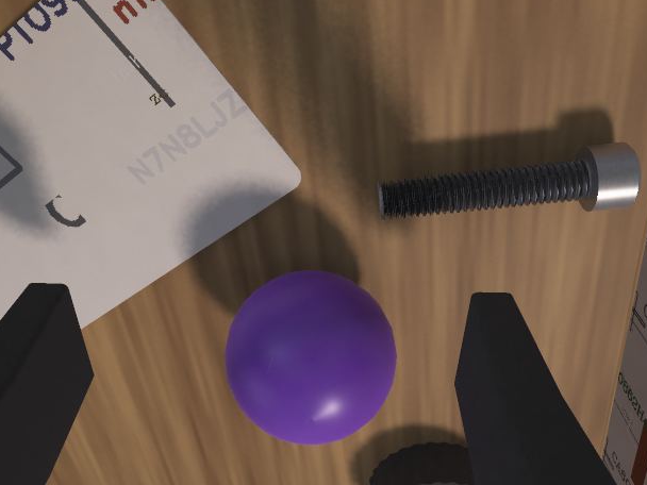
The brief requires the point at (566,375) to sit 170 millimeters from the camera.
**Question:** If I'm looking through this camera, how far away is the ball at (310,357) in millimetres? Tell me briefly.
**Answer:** Its depth is about 108 millimeters.

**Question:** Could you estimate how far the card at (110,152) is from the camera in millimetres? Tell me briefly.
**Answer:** Estimated at 119 millimeters.

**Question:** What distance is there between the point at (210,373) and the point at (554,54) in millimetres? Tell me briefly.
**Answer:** They're about 105 millimeters apart.

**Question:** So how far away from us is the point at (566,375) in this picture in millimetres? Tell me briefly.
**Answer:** I'd say 152 millimeters.

